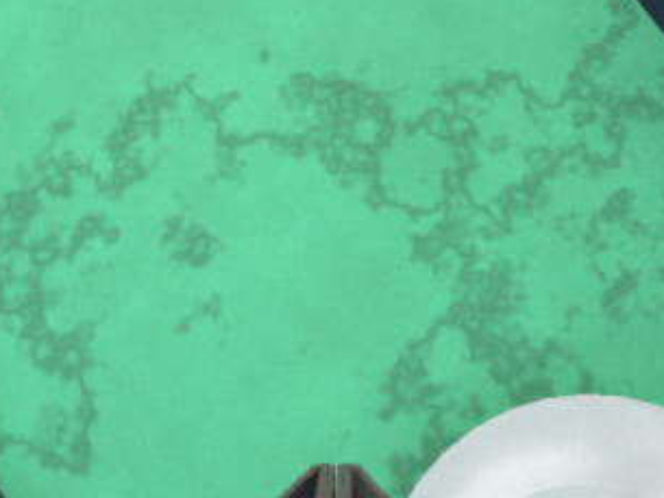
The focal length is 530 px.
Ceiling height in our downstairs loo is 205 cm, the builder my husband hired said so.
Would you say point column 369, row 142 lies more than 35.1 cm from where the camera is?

no

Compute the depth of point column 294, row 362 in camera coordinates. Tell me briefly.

The scene depth at point column 294, row 362 is 21.8 cm.

